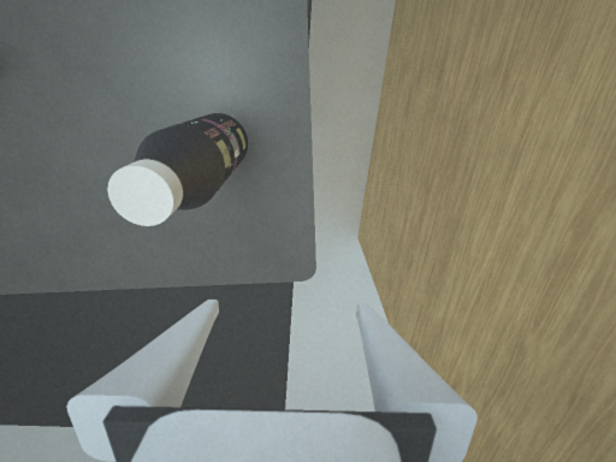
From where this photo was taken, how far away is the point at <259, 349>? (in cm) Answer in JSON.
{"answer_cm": 40.5}

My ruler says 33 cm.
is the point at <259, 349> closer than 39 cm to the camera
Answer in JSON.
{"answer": true}

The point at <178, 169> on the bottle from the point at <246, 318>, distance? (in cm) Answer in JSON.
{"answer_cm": 21.4}

